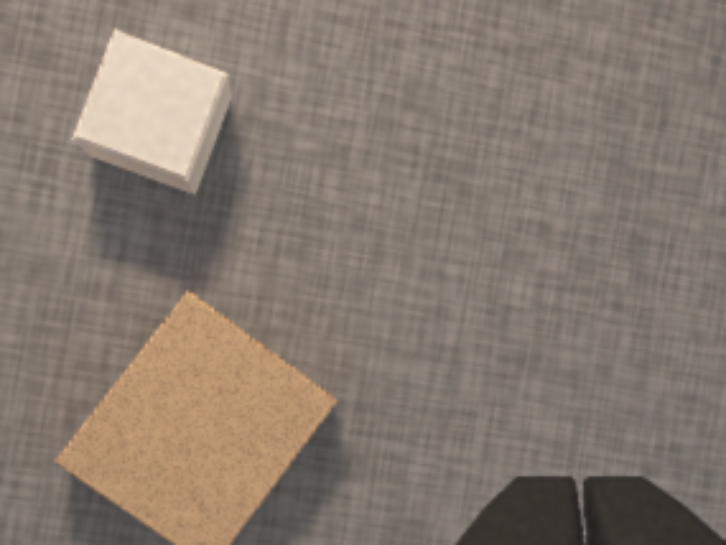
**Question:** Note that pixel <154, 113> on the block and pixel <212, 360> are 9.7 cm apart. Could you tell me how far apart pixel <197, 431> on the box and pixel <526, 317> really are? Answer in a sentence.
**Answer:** Taking depth into account, pixel <197, 431> on the box and pixel <526, 317> are 15.1 cm apart.

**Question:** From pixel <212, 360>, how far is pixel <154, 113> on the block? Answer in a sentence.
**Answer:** As the crow flies, pixel <154, 113> on the block to pixel <212, 360> is 9.7 cm.

